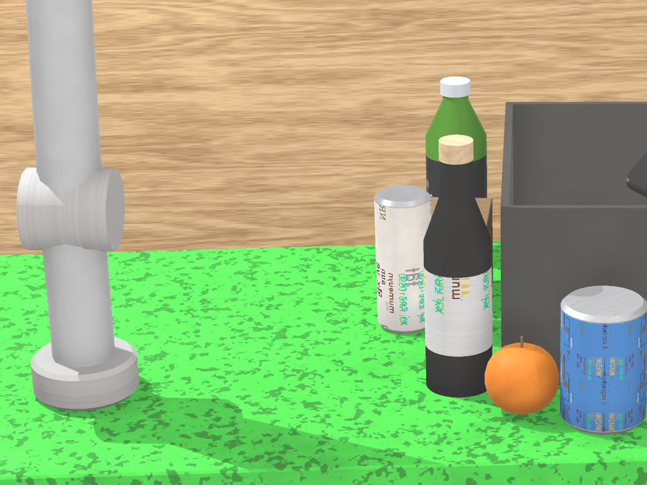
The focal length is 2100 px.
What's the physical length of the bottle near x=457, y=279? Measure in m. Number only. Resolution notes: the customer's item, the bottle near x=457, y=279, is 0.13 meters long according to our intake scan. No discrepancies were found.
0.13
